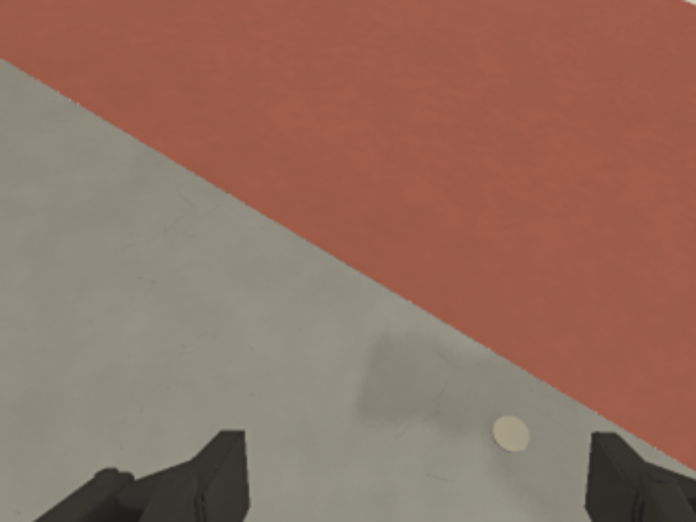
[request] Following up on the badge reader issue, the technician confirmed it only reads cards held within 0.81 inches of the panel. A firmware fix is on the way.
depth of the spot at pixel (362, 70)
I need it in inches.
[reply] roughly 91.8 inches
